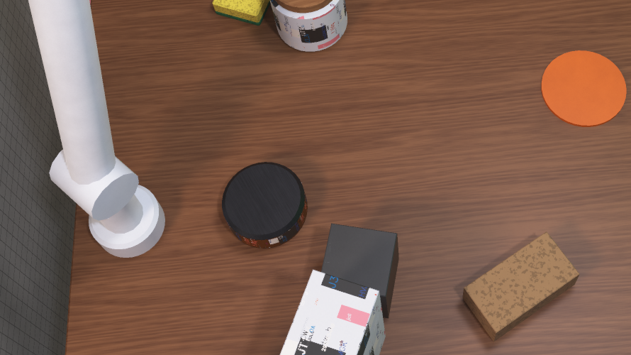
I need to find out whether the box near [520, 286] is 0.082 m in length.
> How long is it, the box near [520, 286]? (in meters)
0.107
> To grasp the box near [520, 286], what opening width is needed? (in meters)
0.057
